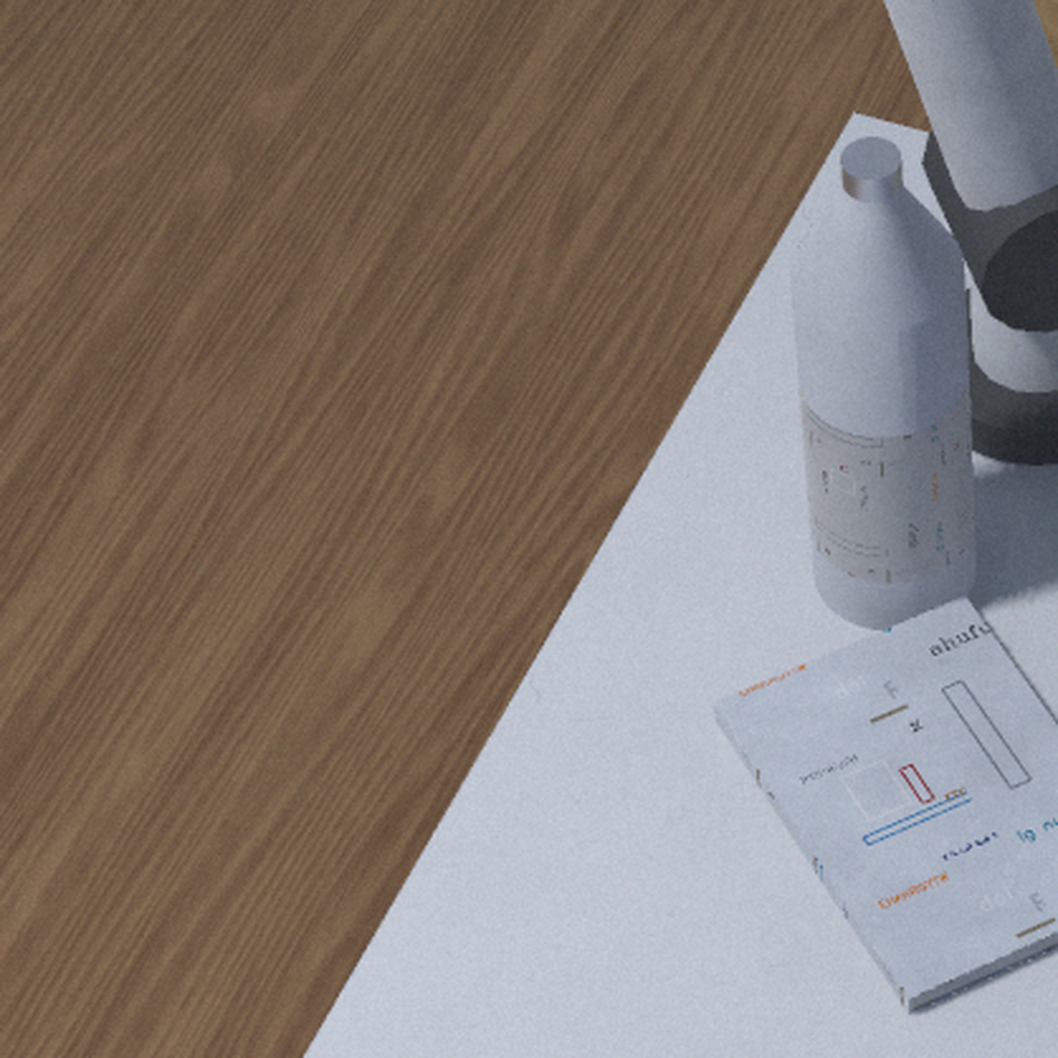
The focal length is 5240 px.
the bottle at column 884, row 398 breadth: 0.3 ft
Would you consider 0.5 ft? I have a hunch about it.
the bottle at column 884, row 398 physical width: 0.3 ft
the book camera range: 8.9 ft
